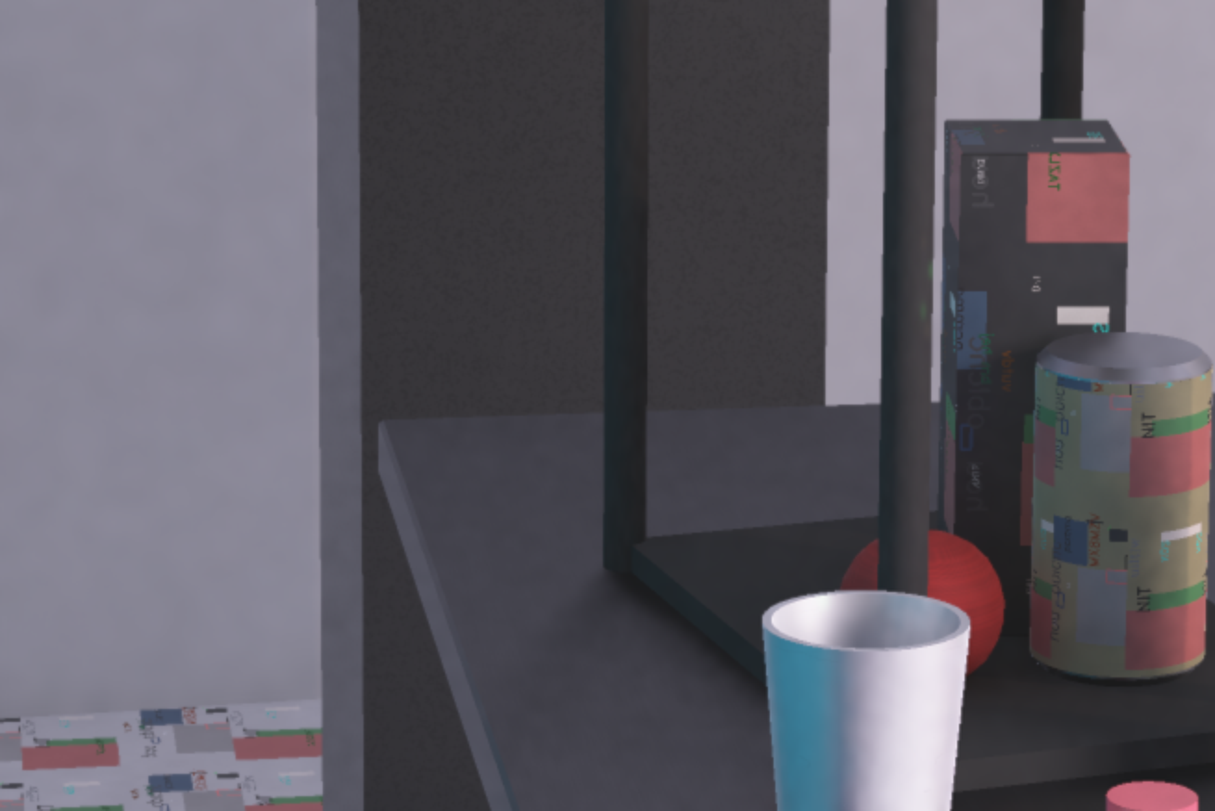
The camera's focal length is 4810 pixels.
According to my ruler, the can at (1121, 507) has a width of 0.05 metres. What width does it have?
0.05 metres
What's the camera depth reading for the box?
about 1.41 metres
